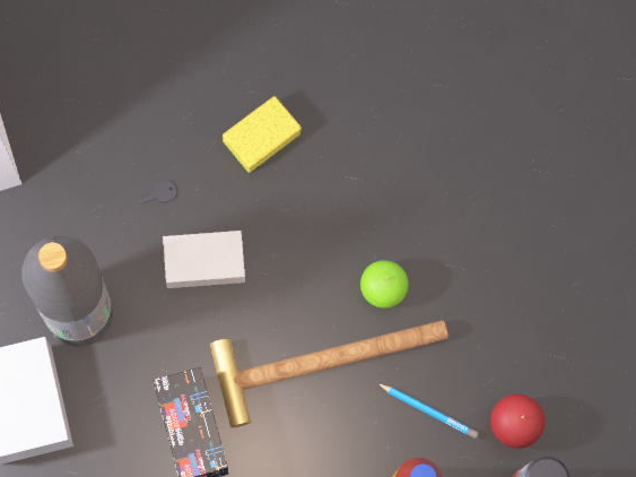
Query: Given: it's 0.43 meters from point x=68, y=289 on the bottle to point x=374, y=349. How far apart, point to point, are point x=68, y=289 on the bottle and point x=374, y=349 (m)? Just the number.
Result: 0.43
